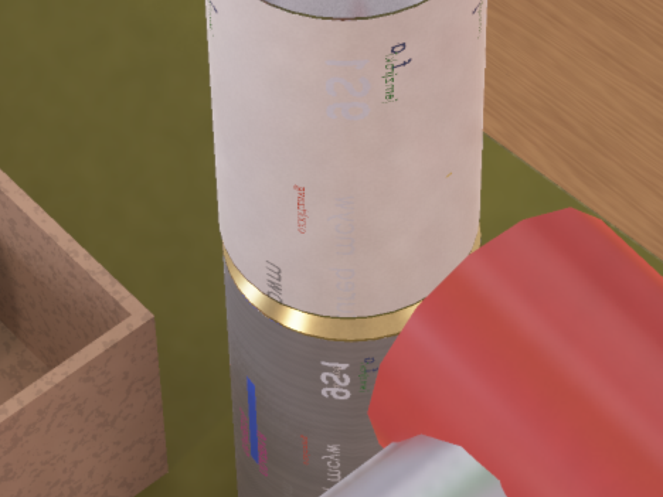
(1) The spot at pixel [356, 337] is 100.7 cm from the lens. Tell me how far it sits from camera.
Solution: 100.7 cm
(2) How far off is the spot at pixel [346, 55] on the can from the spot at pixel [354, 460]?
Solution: Around 18.8 cm
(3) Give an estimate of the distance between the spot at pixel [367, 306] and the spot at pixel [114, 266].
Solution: Around 21.5 cm
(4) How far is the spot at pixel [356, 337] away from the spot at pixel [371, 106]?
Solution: Around 10.3 cm
